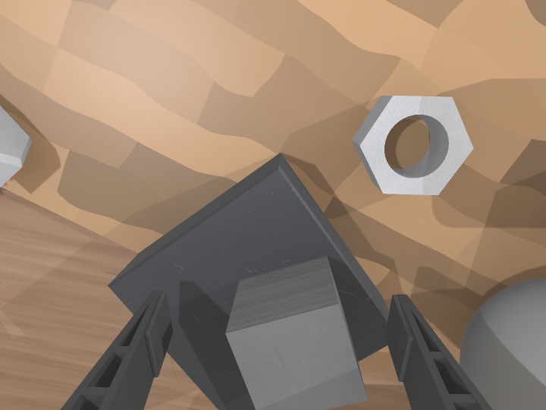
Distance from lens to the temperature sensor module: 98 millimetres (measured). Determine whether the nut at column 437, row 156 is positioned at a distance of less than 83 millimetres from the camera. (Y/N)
N.
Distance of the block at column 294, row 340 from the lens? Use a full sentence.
In camera coordinates, the block at column 294, row 340 has a depth of 97 millimetres.
